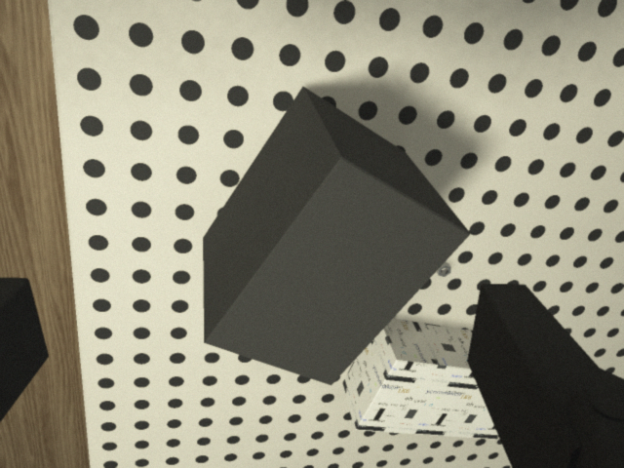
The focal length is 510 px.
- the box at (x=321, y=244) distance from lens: 0.228 m
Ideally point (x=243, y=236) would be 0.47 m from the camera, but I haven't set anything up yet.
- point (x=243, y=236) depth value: 0.264 m
